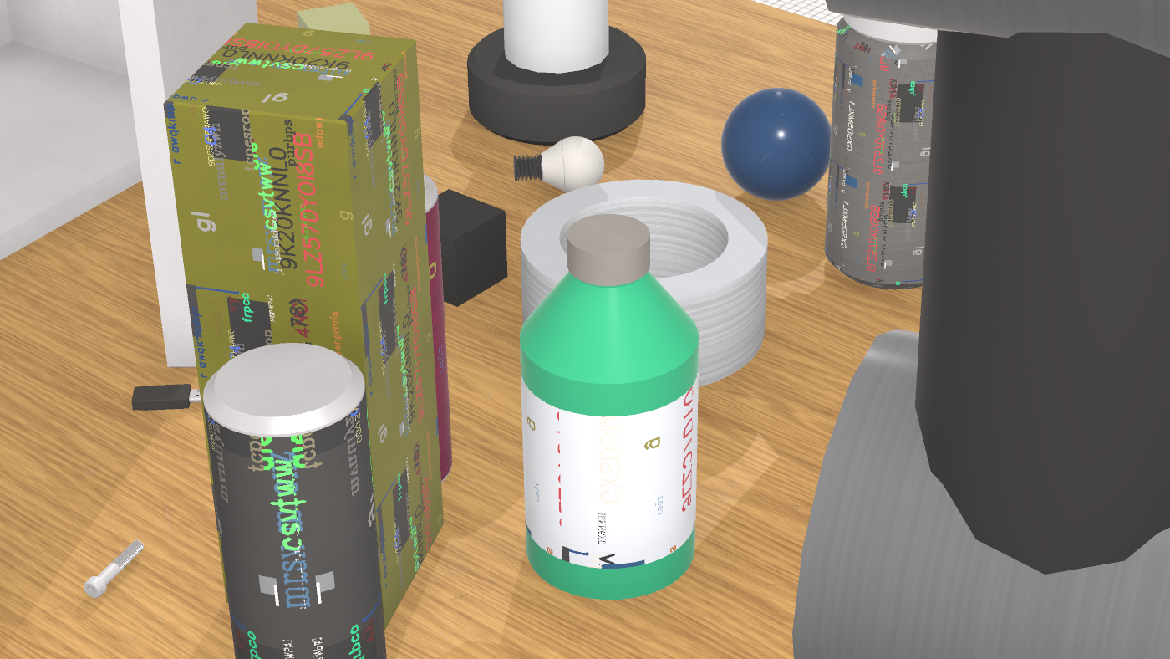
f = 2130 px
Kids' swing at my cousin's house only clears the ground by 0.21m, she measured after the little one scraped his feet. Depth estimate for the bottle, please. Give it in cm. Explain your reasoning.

True size ~ 14.9 cm
Opposite edges: (609, 214), (609, 599)
Apparent size = 599 - 214 = 385 px
Depth = focal length * true size / apparent size = 2130 * 14.9 / 385 = 82.4 cm
